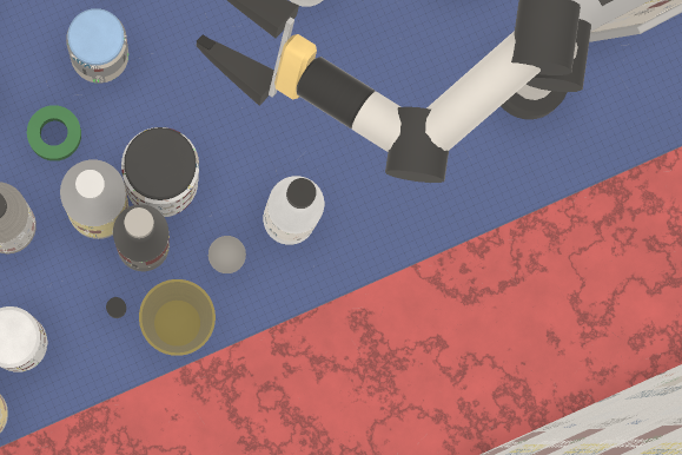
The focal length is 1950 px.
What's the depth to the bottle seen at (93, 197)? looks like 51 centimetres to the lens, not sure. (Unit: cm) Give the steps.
Physical size ≈ 6.8 cm
Edges: (64, 207), (126, 191)
Apparent size = sqrt((126 - 64)^2 + (207 - 191)^2) = 64 px
Distance from the camera = focal length * physical size / apparent size = 1950 * 6.8 / 64 = 207.2 cm
